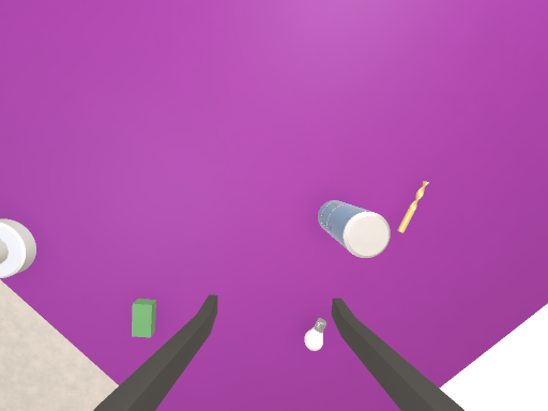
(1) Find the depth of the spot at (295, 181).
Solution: 0.385 m.
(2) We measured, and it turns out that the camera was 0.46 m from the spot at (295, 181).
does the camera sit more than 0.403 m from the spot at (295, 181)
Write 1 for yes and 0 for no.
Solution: 1
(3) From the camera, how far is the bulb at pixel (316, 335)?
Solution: 0.468 m.
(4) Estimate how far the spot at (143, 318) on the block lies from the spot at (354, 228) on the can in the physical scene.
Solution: 0.429 m.
